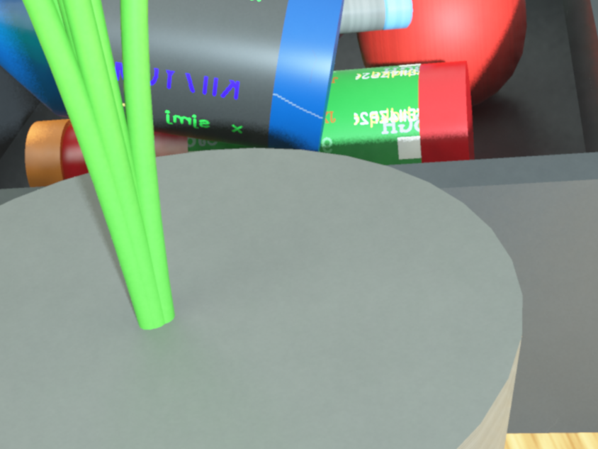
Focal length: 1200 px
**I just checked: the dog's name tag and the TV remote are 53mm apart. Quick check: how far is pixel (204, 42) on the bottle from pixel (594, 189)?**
121mm

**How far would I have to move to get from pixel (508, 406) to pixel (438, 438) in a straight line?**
23mm

